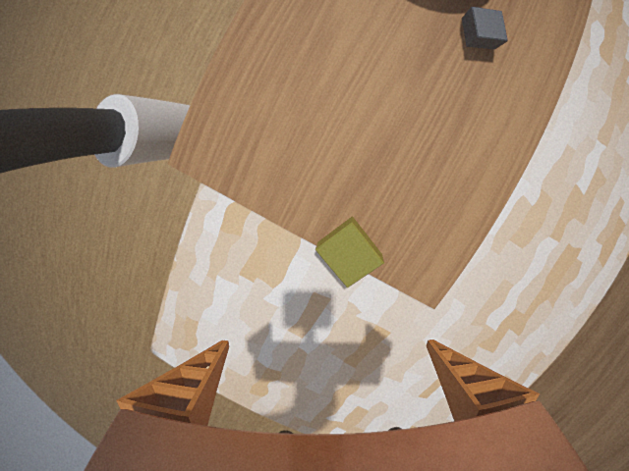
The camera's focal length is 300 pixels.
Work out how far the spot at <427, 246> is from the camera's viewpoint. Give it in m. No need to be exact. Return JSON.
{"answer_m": 0.3}

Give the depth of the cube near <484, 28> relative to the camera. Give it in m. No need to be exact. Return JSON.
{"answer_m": 0.2}

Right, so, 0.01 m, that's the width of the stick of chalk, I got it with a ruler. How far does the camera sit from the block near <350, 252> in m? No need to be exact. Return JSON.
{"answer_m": 0.28}

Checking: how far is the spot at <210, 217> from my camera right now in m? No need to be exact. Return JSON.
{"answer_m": 0.32}

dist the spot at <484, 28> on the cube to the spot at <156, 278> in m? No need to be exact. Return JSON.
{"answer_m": 1.58}

